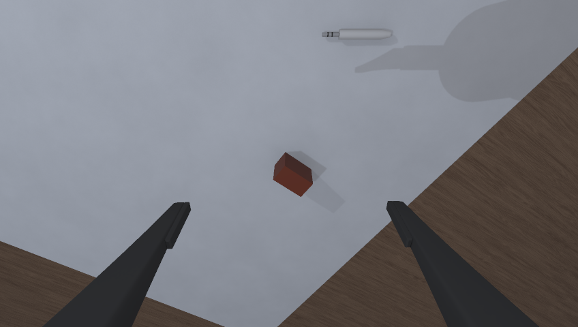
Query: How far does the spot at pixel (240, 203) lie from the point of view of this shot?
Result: 0.327 m
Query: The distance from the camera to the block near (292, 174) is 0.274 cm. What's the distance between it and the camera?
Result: It looks closer to 0.274 m, so I'd double-check that 0.274 cm.
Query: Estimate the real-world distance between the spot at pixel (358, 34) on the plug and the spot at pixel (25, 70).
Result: 0.294 m
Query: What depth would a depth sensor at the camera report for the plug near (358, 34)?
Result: 0.235 m
